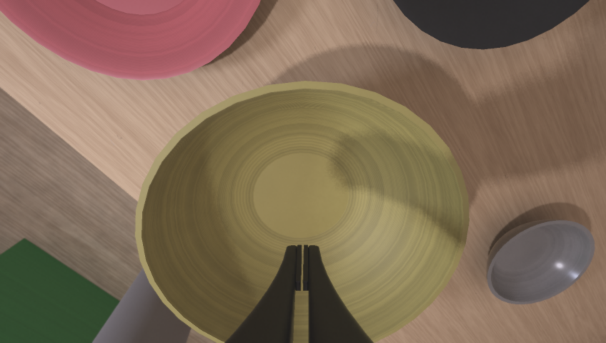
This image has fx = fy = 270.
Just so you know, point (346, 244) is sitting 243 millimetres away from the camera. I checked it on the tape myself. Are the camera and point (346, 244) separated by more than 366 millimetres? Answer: Nope.
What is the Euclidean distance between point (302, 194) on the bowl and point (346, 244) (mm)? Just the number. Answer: 62
